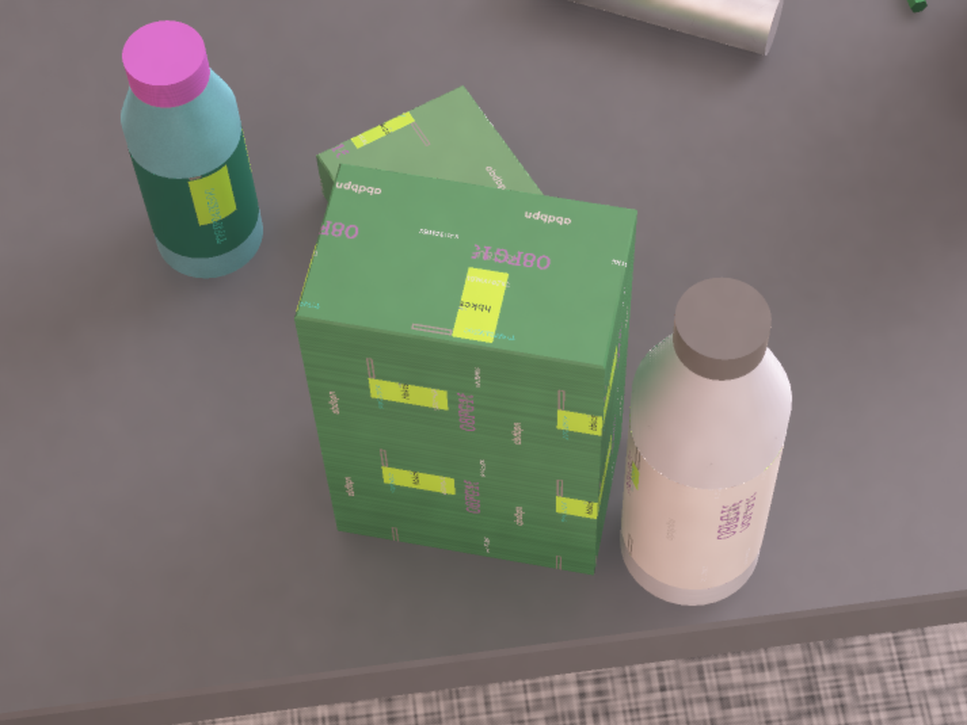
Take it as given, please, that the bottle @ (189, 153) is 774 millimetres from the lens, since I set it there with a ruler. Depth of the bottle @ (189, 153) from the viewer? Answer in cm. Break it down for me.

Depth ~ 77.4 cm (your figure)
No estimate is needed, so the answer is 77.4 cm.
